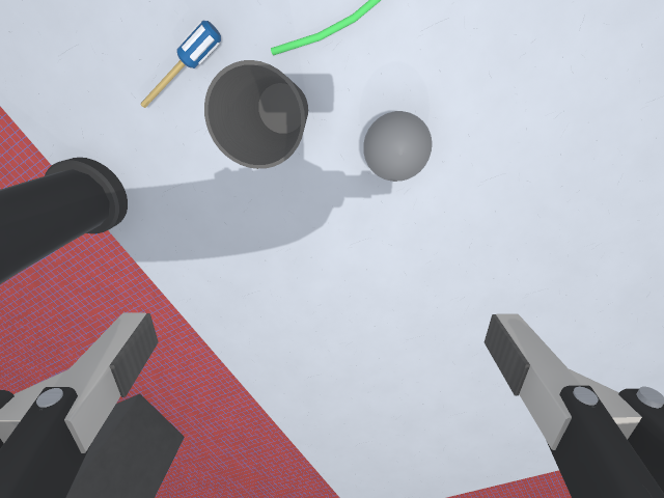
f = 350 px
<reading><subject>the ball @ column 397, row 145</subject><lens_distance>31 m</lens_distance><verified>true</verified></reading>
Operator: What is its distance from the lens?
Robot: That 31 m doesn't fit this picture. I'd estimate 31.3 centimetres.
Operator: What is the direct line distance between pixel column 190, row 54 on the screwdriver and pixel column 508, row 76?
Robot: 30.9 centimetres
